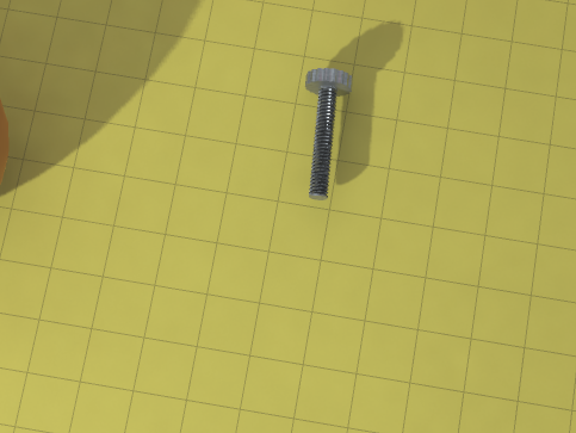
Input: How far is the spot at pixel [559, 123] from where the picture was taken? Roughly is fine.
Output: About 42 centimeters.
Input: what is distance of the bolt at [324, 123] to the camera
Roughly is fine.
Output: About 41 centimeters.
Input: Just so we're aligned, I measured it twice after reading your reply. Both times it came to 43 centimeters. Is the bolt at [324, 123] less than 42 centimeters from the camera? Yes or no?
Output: No.
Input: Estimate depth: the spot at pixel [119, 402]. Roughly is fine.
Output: About 42 centimeters.
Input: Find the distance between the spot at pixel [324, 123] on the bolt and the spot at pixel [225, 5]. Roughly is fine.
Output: About 6 centimeters.
